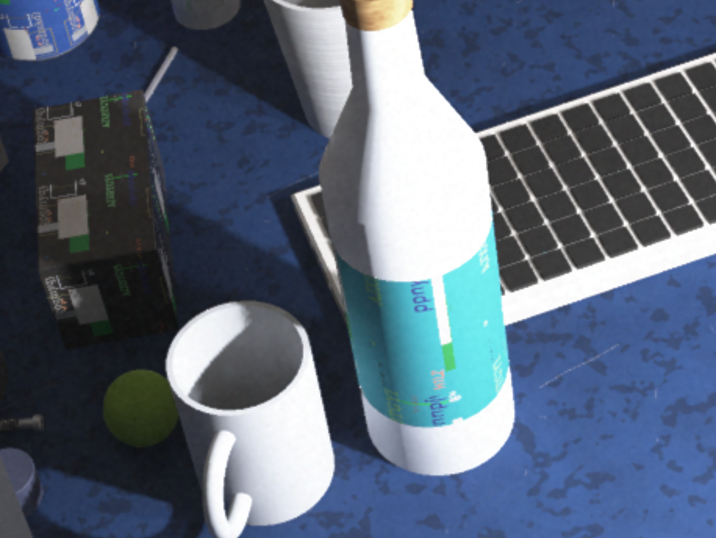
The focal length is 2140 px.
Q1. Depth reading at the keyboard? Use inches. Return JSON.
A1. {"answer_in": 46.1}

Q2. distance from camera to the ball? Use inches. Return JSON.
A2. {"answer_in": 43}

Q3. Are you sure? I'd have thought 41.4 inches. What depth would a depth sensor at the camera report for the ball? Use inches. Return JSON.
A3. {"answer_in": 43}

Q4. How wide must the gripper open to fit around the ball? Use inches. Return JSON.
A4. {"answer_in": 1.4}

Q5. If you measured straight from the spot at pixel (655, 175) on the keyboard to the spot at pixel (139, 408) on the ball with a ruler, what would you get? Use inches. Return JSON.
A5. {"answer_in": 12.3}

